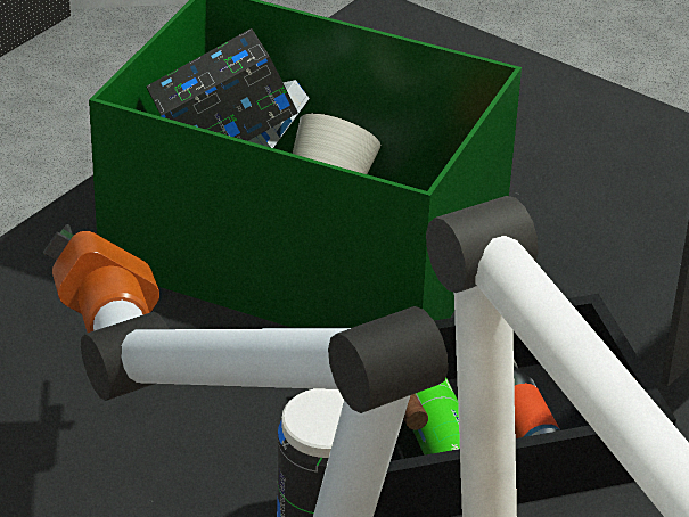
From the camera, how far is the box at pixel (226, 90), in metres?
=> The box at pixel (226, 90) sits about 2.12 metres away.
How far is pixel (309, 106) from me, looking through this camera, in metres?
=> Maybe 2.29 metres.
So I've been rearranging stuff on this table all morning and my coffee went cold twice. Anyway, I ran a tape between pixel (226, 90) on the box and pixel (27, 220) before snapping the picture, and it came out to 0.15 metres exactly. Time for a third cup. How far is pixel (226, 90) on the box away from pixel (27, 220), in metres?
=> Straight line: 0.15 metres.
